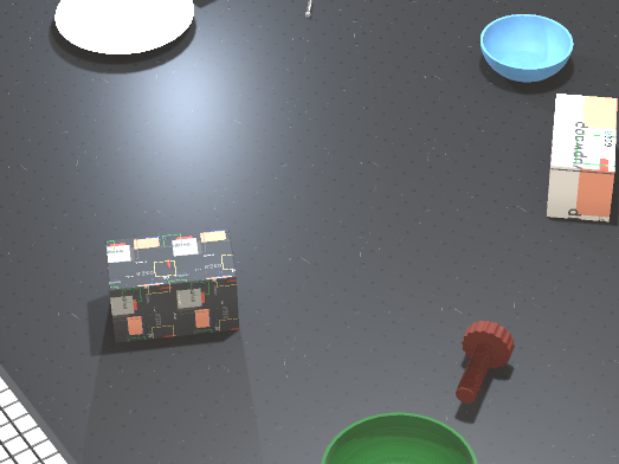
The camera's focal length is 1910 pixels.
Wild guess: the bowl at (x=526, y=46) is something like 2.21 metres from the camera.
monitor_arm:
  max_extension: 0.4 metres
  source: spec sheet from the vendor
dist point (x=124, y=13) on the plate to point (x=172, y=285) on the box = 0.54 metres
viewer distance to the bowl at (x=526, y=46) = 2.17 metres
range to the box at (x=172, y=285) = 1.8 metres
